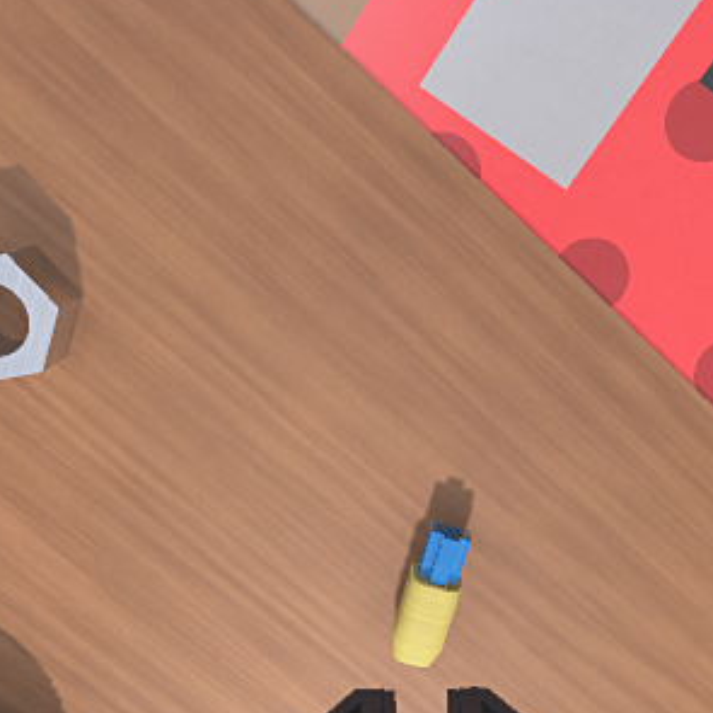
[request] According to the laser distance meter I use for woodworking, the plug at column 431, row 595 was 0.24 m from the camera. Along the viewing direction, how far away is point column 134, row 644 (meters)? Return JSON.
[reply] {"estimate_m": 0.27}
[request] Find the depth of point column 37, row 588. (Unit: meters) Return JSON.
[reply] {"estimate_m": 0.27}
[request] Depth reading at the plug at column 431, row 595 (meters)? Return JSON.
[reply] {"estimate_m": 0.24}
